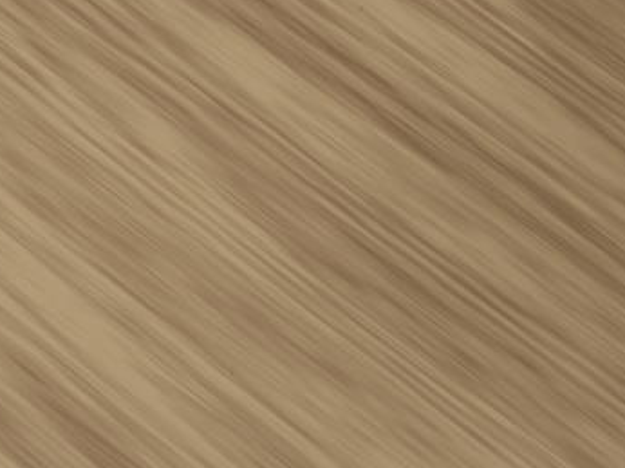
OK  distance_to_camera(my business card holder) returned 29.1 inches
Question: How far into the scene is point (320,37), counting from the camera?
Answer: 9.9 inches

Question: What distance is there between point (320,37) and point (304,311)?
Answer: 3 inches

